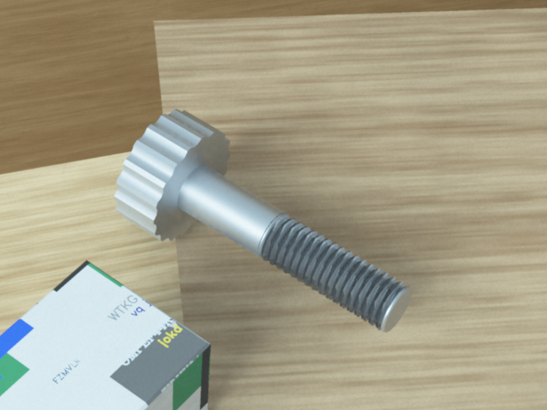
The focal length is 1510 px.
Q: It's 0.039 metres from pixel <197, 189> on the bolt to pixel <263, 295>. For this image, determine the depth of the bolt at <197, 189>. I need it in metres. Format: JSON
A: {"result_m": 0.459}
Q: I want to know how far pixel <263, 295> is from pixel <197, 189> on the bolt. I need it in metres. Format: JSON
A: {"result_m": 0.039}
